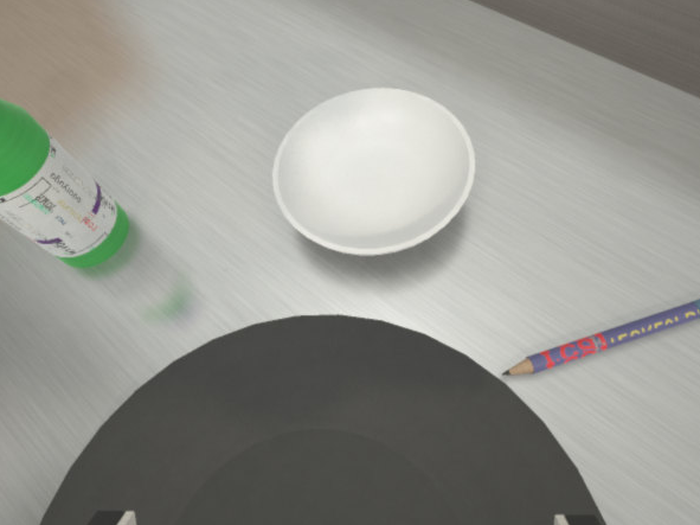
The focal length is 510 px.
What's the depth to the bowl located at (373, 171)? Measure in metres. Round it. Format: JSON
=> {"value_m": 0.32}
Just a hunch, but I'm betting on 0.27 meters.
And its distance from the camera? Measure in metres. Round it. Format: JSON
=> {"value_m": 0.32}
